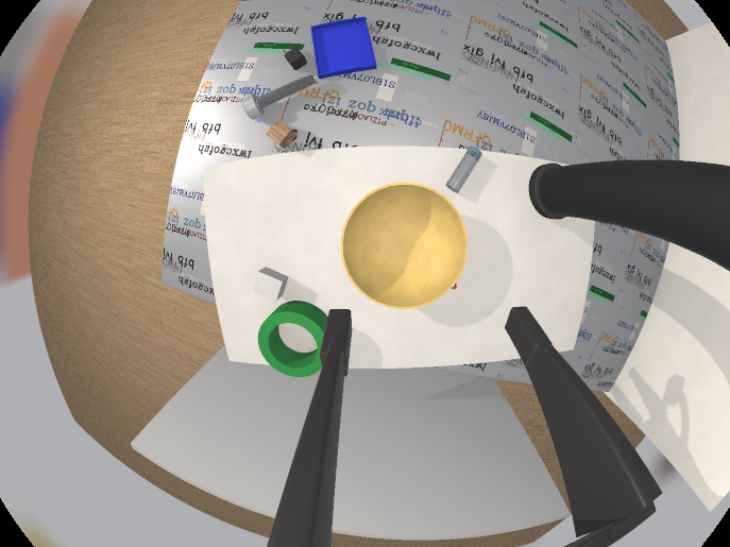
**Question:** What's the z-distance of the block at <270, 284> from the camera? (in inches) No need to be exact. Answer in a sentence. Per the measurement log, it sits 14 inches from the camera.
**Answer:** It's 14 inches away.

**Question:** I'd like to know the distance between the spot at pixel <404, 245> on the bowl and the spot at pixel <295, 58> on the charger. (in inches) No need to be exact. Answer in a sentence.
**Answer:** I get 12 inches.

